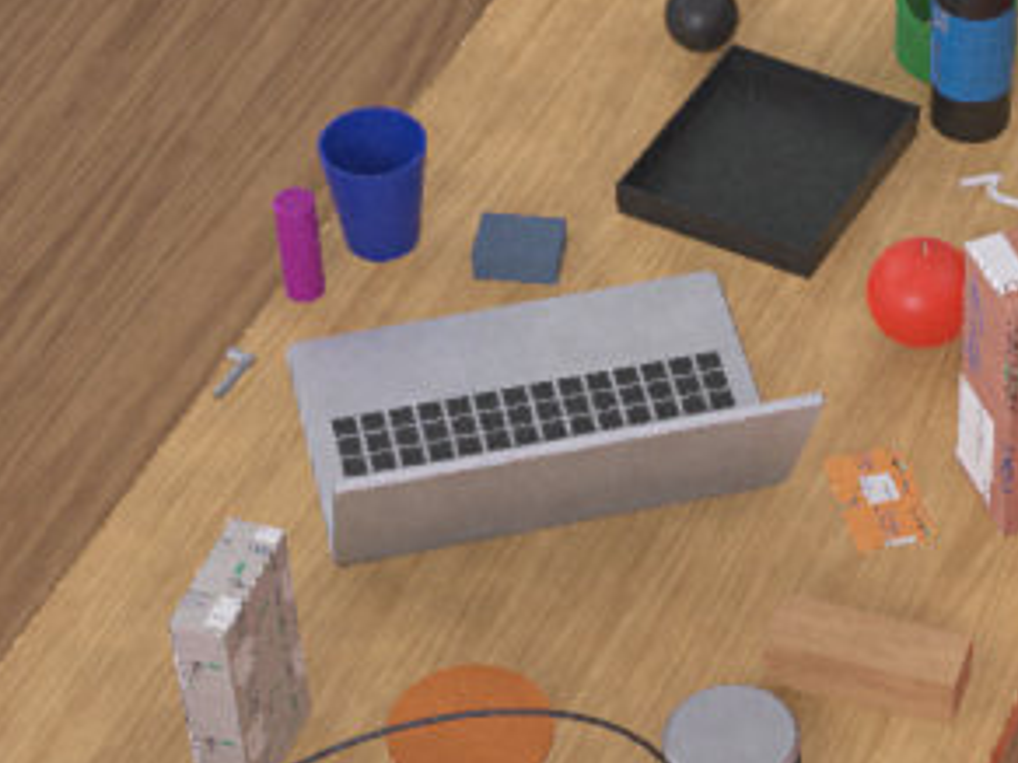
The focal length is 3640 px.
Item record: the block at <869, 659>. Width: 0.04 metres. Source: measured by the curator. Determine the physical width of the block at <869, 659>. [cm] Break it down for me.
True span ~ 4.0 cm (from the question)
No estimate is needed, so the answer is 4.0 cm.
